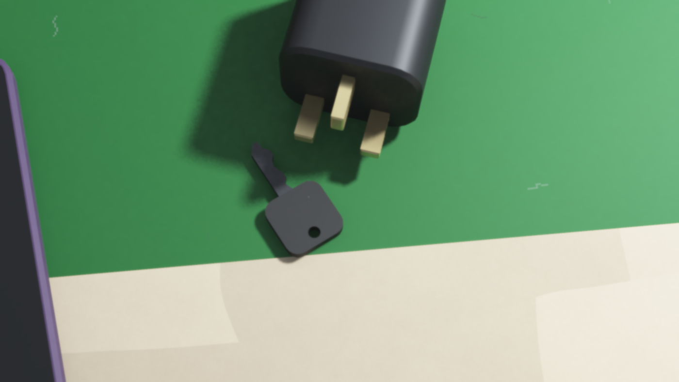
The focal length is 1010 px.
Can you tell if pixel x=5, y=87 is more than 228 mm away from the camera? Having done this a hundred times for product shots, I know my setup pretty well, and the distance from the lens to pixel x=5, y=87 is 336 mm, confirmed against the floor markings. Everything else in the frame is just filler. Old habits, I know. yes
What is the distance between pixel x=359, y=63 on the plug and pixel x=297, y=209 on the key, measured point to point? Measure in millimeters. 53 mm
